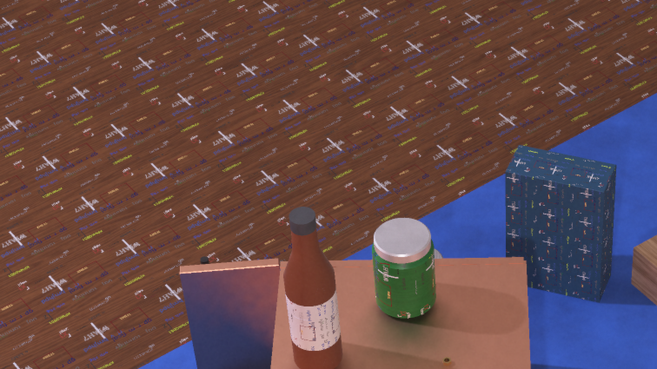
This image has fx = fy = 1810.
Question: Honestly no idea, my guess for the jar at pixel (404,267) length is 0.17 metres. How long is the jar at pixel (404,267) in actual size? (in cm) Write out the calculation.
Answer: Distance from the camera: about 222.3 cm
Edge pixels: (401, 218), (406, 317)
Size in pixels = sqrt((406 - 401)^2 + (317 - 218)^2) = 99 px
Physical size = distance from the camera * size in pixels / focal length = 222.3 * 99 / 1810 = 12.2 cm
